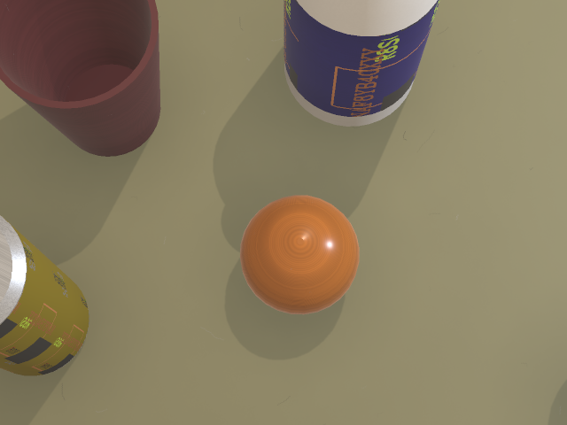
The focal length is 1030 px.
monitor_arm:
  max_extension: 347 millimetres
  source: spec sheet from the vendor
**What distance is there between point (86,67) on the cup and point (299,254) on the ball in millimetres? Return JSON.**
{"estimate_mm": 162}

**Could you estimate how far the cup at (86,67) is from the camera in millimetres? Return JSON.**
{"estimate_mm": 533}

